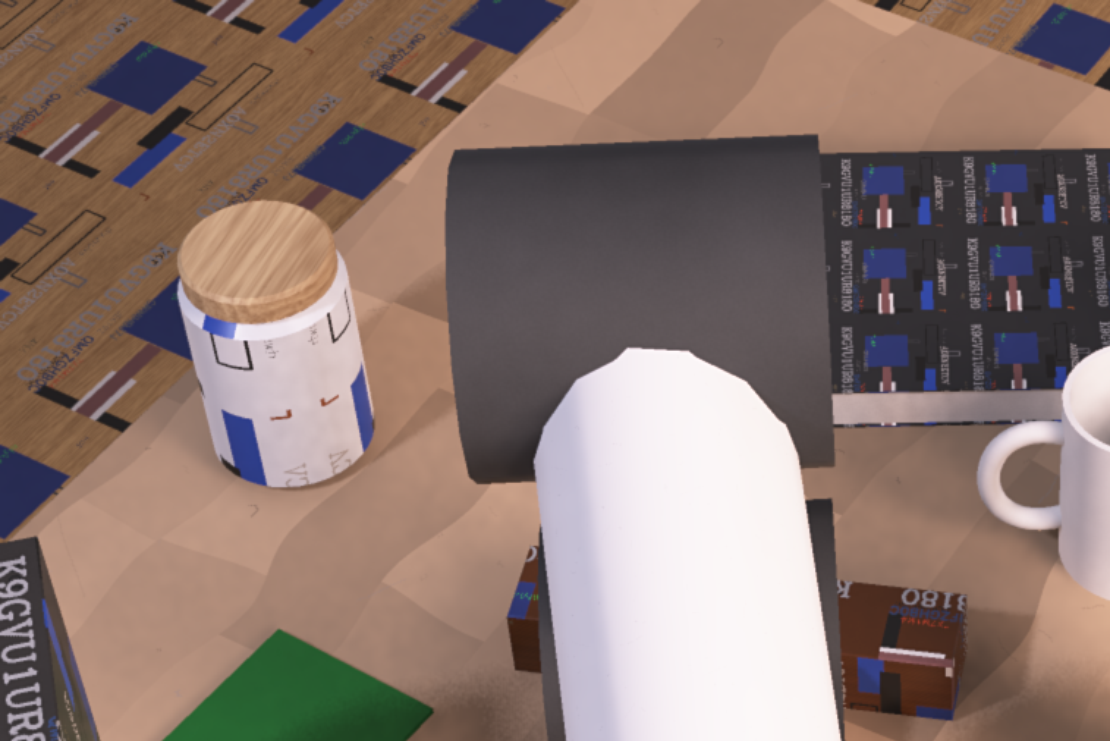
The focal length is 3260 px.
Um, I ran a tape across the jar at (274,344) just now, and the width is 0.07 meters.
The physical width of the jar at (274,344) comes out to 0.07 meters.
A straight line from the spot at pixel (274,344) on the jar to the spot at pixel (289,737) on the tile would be 0.17 meters long.
